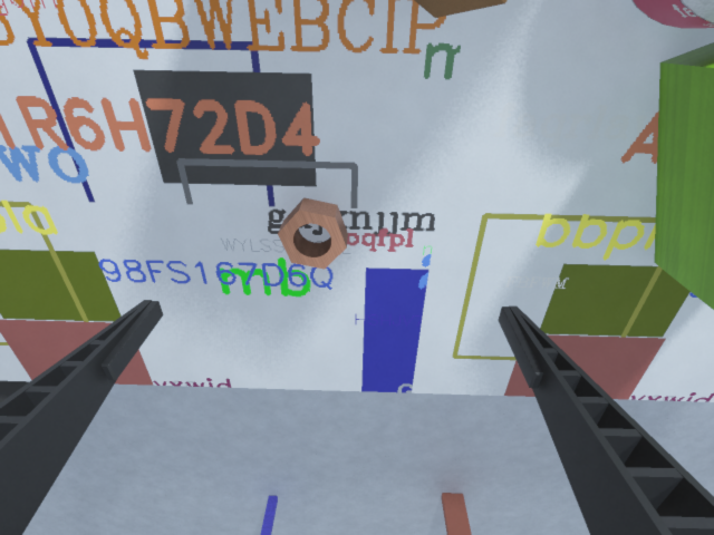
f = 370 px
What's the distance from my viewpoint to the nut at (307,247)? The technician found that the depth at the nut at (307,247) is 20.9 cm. 20.9 cm from the camera.
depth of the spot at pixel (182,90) The camera is 17.5 cm from the spot at pixel (182,90).
